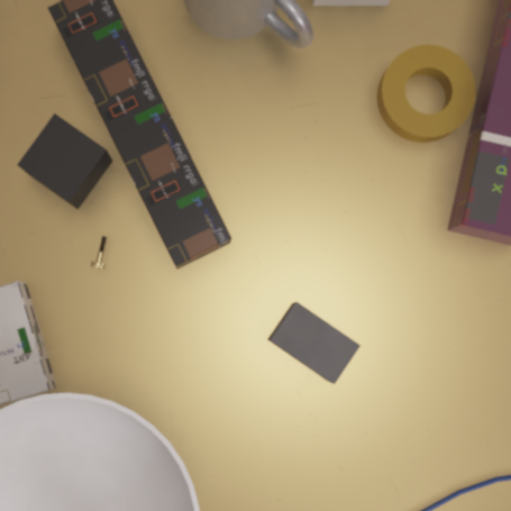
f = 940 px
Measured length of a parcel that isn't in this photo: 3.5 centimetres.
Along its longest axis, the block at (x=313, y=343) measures 5.1 centimetres.
